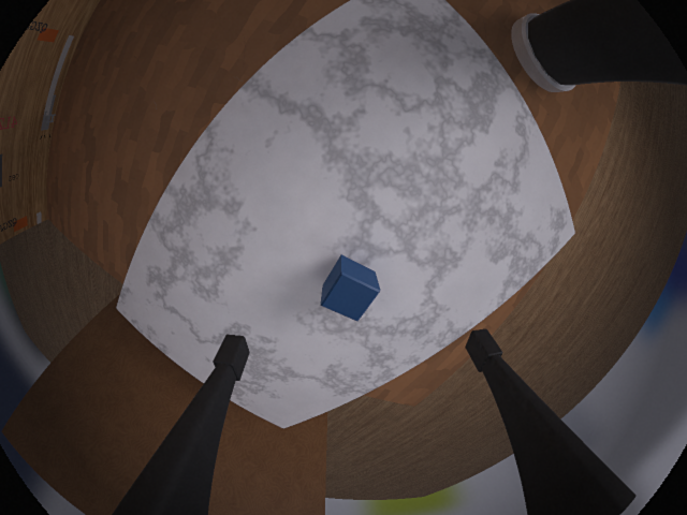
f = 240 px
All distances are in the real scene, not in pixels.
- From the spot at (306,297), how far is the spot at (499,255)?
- Roughly 20.6 centimeters
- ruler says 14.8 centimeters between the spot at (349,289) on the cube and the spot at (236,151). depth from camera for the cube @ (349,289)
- Roughly 19 centimeters
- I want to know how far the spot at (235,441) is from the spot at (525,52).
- Roughly 79.5 centimeters
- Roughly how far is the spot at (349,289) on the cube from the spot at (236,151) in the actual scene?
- 14.8 centimeters
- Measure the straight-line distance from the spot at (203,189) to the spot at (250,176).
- Roughly 4.9 centimeters
